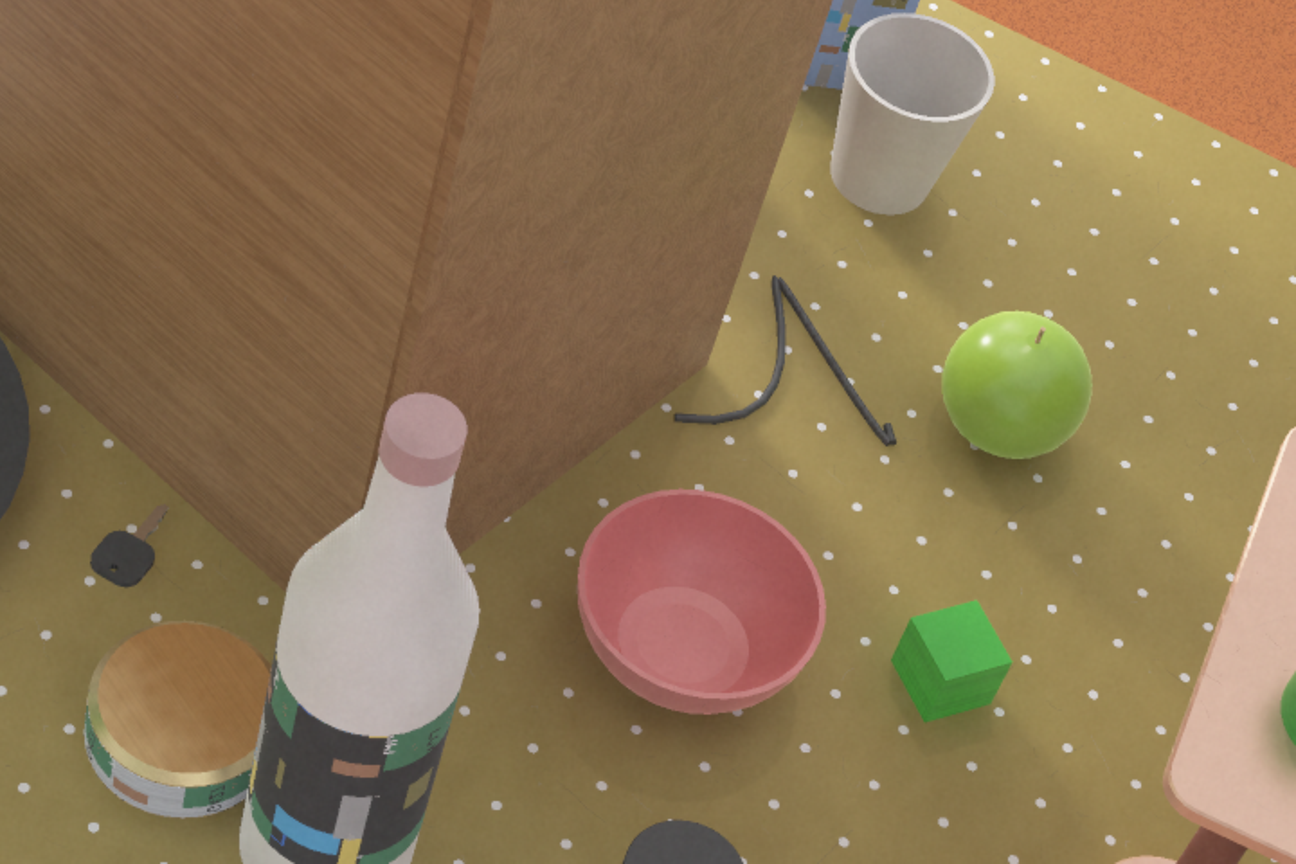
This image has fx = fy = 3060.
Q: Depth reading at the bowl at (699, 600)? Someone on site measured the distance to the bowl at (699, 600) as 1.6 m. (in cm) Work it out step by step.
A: Depth ~ 160.0 cm, as given
There's nothing to calculate: the depth is 160.0 cm.
